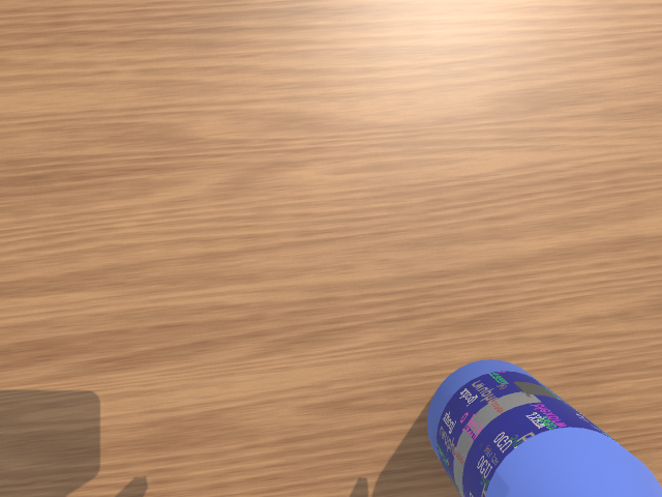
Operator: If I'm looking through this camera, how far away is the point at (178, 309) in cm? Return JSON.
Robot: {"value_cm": 24}
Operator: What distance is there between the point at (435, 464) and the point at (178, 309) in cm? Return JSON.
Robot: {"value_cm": 10}
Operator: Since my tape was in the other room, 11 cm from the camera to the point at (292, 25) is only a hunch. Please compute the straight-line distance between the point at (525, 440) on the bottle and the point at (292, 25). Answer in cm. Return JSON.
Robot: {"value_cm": 14}
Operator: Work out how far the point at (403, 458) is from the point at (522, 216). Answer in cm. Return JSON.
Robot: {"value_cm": 9}
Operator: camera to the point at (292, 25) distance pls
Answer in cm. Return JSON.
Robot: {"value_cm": 23}
